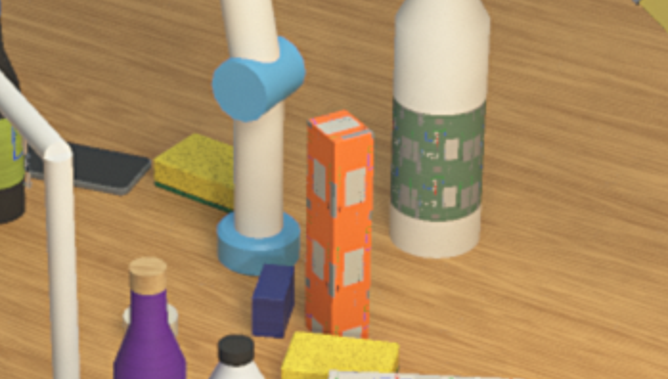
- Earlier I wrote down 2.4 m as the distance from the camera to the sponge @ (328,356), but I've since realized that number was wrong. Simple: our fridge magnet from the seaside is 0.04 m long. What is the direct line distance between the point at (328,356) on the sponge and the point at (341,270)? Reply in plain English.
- Taking depth into account, the point at (328,356) on the sponge and the point at (341,270) are 0.08 m apart.
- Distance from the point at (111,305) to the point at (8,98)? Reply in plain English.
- In the real scene, the point at (8,98) and the point at (111,305) are separated by 0.4 m, point to point.
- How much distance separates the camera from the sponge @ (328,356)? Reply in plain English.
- The sponge @ (328,356) has a depth from the camera of 2.52 m.
